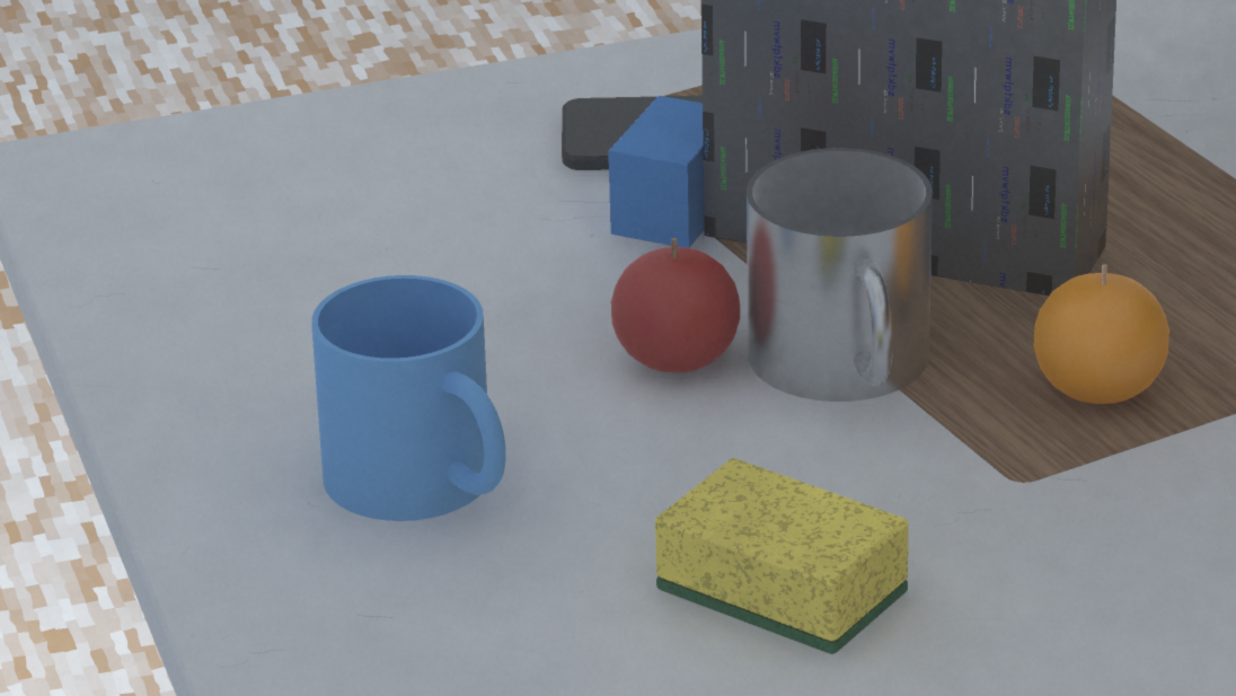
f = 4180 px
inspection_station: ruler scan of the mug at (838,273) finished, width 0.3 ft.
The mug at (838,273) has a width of 0.3 ft.
